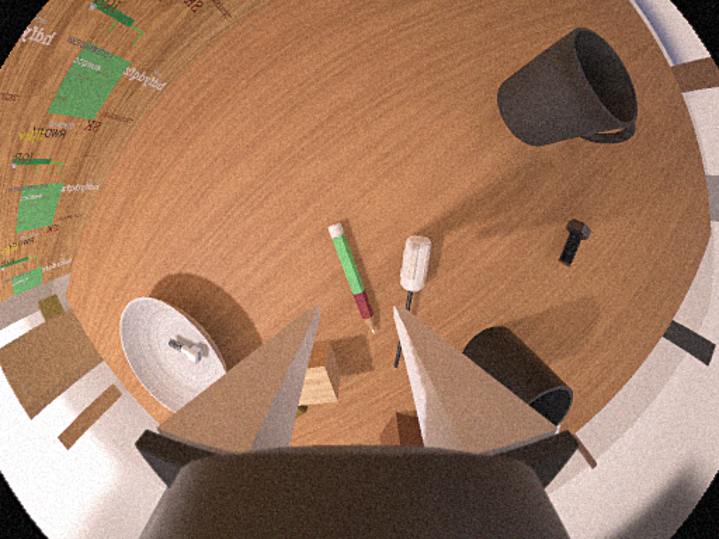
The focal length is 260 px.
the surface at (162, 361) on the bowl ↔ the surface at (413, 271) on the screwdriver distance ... 12 inches.
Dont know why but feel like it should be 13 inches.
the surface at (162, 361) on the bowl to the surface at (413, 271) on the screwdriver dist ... 12 inches.
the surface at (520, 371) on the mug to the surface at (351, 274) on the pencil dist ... 6 inches.
